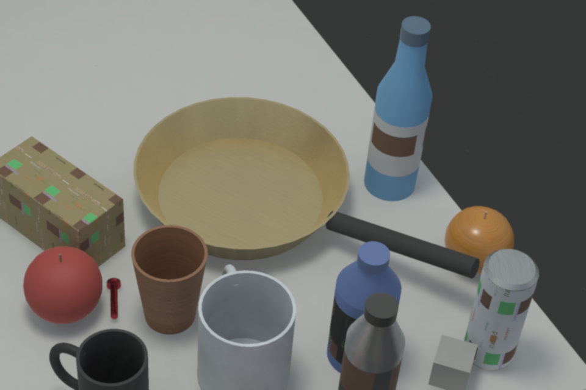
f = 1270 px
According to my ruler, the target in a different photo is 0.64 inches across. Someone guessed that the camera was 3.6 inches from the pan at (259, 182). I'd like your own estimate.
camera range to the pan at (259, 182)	57.2 inches
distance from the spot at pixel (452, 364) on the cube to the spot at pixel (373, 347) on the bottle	5.4 inches
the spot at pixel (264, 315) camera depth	49.7 inches
